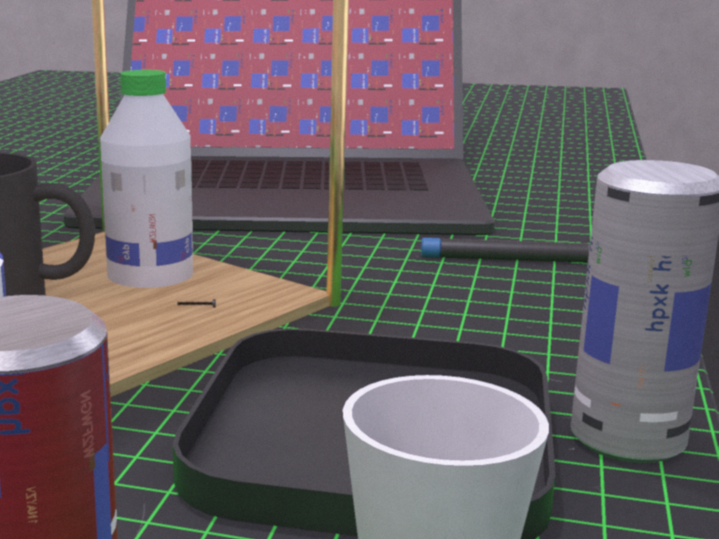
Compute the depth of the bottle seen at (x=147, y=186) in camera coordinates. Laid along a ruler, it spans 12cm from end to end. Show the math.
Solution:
Actual span = 12.0 cm (given)
Edges: (143, 70), (149, 286)
Span in pixels = √((149 − 143)² + (286 − 70)²) = 216 px
Focal length ≈ 1060 px
Distance from the camera = focal length × actual span / span in pixels = 1060 × 12.0 / 216 = 58.9 cm
